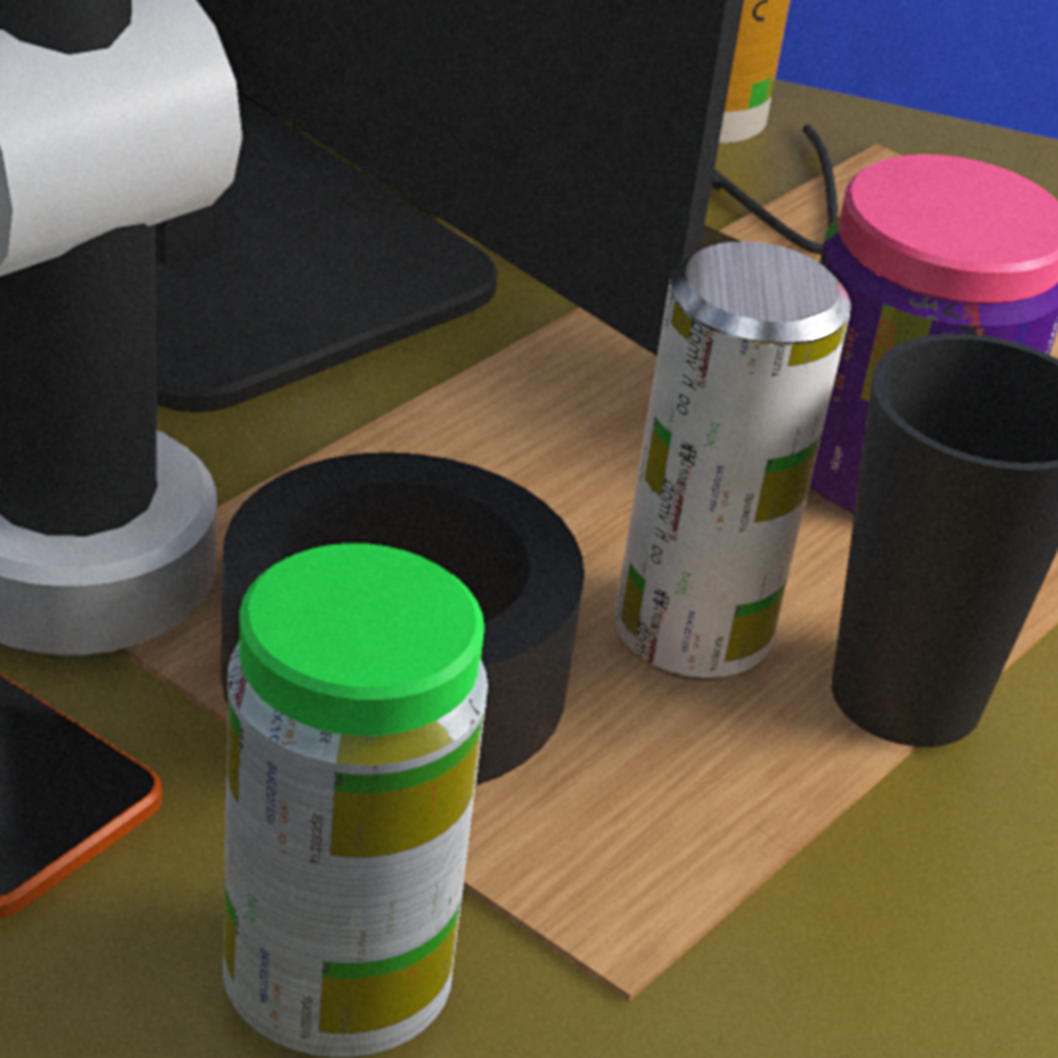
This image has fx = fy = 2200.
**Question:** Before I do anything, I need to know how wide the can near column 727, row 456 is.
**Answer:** approx. 52 mm

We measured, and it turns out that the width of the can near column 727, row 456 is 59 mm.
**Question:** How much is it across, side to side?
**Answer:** 59 mm

